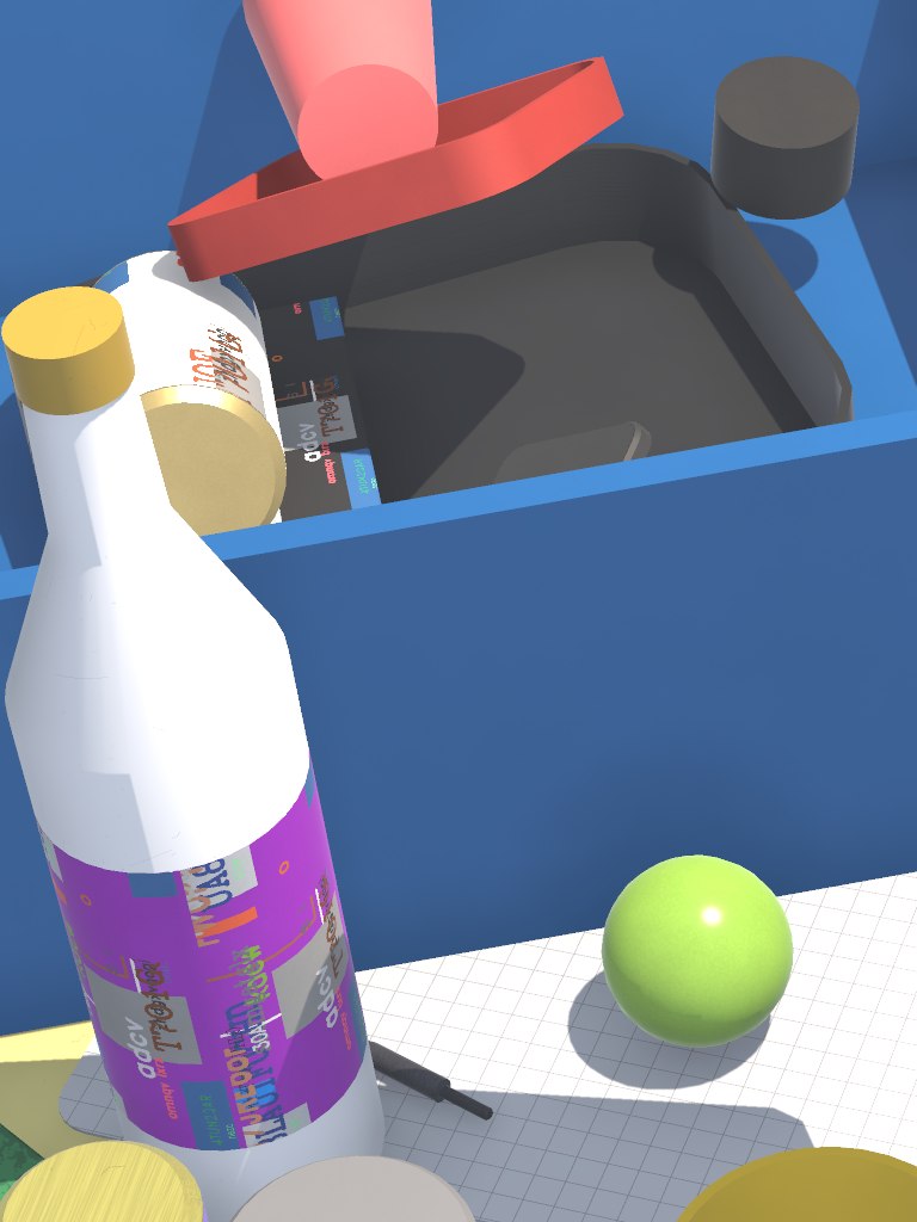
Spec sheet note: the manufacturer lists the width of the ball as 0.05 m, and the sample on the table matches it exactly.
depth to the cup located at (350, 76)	1.1 m.
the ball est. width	0.05 m.
